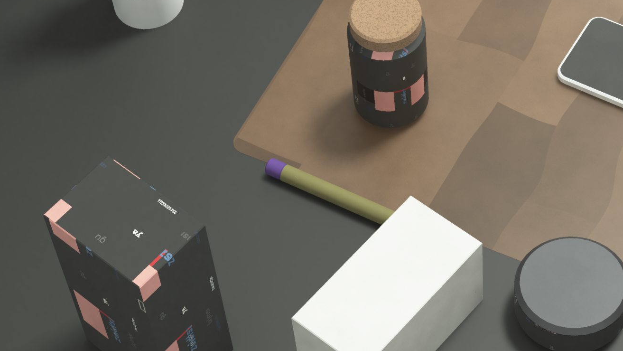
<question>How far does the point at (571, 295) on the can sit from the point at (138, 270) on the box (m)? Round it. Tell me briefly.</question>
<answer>Approximately 0.3 meters.</answer>
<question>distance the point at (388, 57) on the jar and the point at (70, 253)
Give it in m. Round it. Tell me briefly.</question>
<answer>That's roughly 0.3 meters.</answer>
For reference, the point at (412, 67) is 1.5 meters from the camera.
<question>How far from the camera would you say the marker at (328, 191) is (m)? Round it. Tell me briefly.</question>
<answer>1.5 meters.</answer>
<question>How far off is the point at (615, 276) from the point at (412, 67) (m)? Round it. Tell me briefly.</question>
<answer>It comes to 0.2 meters.</answer>
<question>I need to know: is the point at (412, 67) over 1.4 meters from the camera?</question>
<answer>yes</answer>
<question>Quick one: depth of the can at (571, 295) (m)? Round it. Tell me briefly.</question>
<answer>It's 1.4 meters away.</answer>
